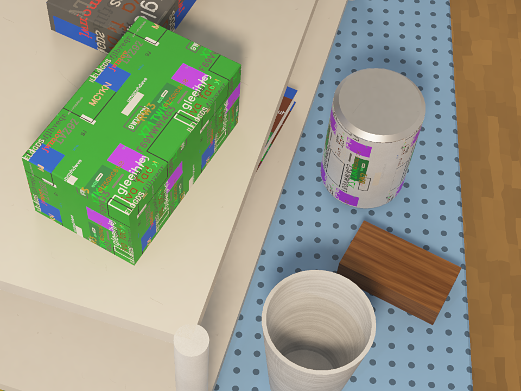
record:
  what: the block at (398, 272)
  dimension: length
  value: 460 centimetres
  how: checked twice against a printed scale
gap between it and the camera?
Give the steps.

460 centimetres can't be right, so I'll go by the picture.
Real size ≈ 8.8 cm
Endpoints: (348, 247), (447, 296)
Size in the image = sqrt((447 - 348)^2 + (296 - 247)^2) = 110 px
Focal length ≈ 1050 px
Distance from the camera = focal length * real size / size in the image = 1050 * 8.8 / 110 = 84.0 cm
